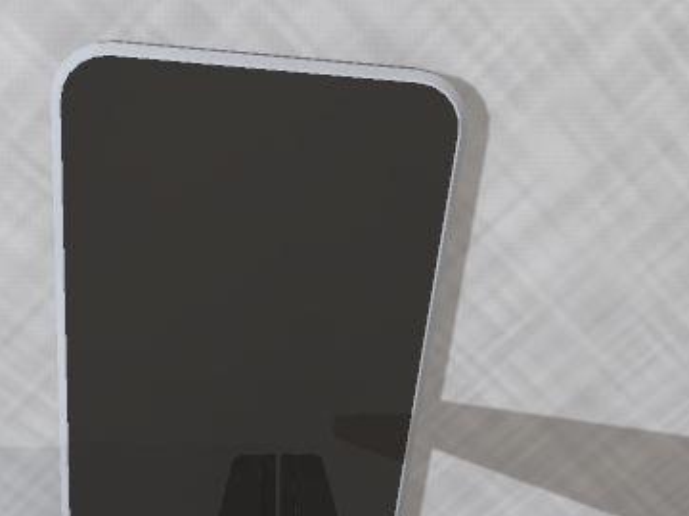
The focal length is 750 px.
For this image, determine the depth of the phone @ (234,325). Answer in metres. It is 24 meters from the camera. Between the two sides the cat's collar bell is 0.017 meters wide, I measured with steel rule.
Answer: It looks closer to 0.142 meters, so I'd double-check that 24 meters.
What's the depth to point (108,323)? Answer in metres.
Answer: Roughly 0.139 meters from the viewpoint.
